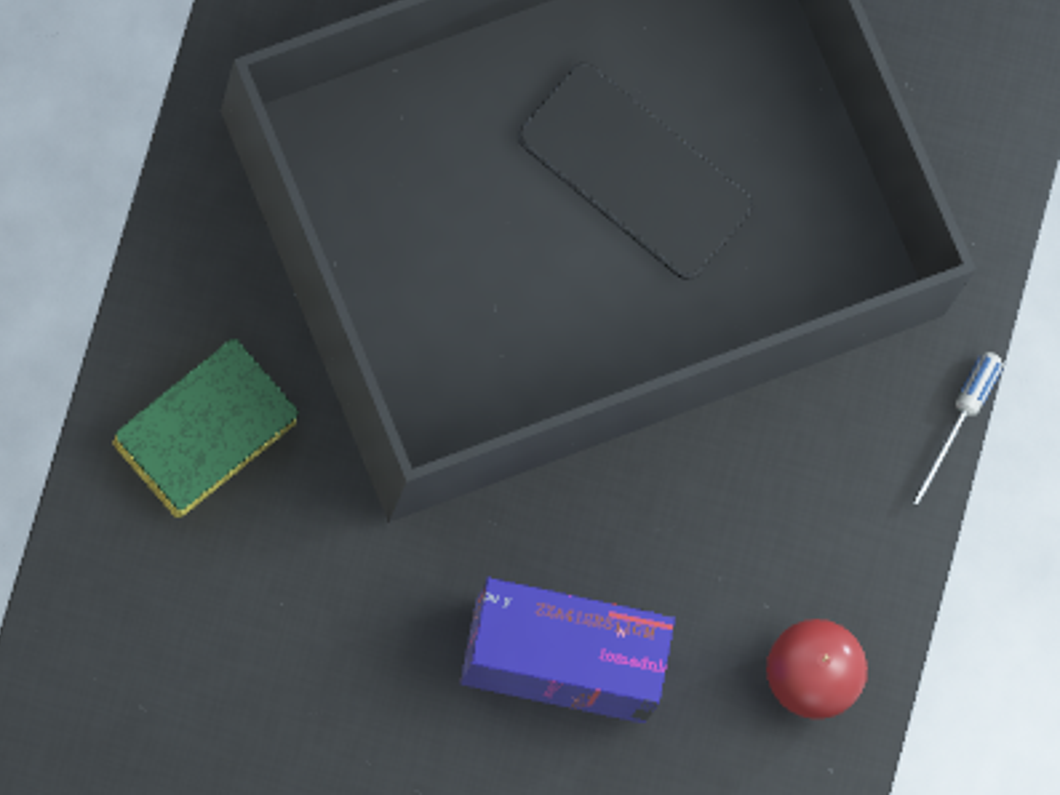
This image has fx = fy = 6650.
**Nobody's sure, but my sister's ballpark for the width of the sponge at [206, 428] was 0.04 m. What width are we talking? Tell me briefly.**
Somewhere near 0.07 m.

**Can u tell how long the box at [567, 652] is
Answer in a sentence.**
It's about 0.13 m long.

